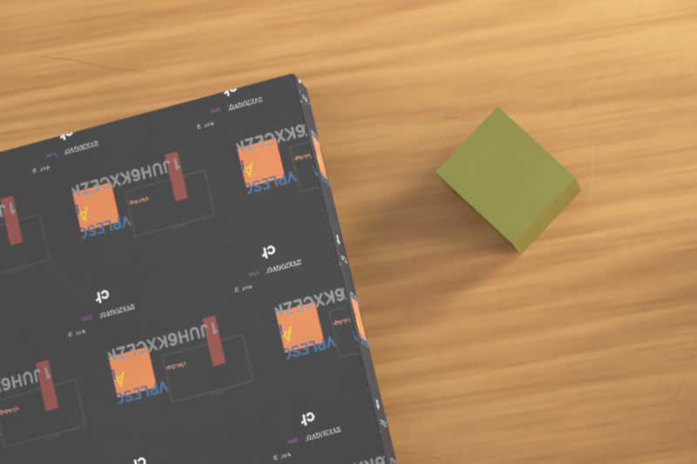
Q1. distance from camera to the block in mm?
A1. 1041 millimetres

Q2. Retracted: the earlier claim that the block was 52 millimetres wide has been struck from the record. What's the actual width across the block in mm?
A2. 47 millimetres

